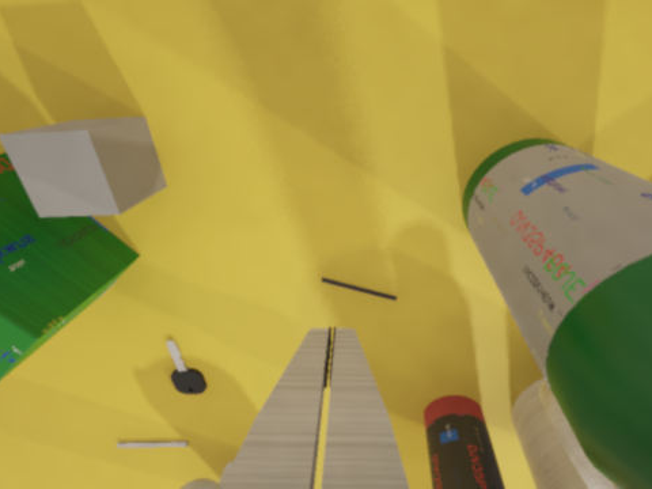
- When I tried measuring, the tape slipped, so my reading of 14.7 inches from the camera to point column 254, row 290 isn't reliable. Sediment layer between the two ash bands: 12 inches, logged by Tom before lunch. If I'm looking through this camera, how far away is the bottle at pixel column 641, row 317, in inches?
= 2.5
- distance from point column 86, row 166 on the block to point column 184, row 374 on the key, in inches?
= 6.6
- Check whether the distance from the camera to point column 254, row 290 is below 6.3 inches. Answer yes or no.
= No
